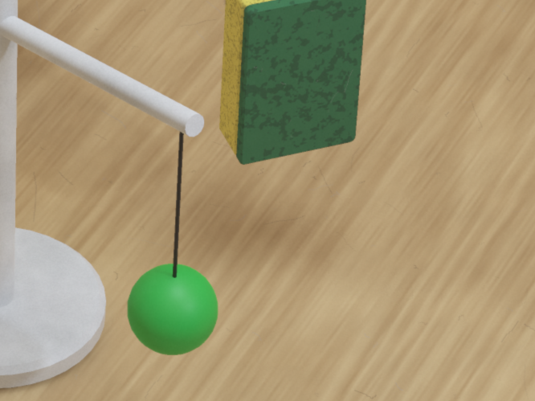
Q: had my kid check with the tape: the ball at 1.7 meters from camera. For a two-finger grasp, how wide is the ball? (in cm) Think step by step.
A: Distance from the camera = 170.0 cm (as stated)
Edge pixels: (127, 309), (218, 309)
Size in pixels = 218 - 127 = 91 px
Focal length ≈ 3460 px
Real size = distance from the camera · size in pixels / focal length = 170.0 · 91 / 3460 = 4.5 cm
